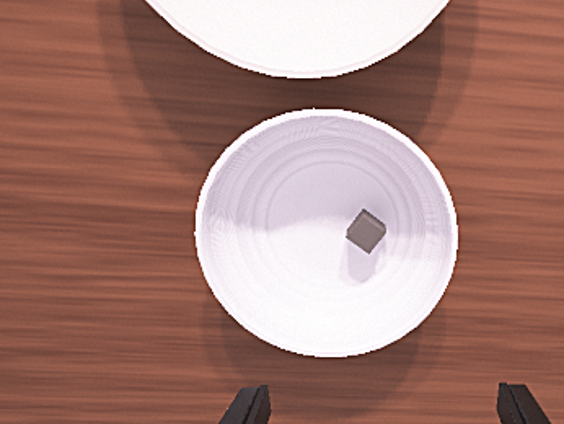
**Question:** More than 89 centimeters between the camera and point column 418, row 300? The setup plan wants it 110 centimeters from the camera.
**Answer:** Nope.

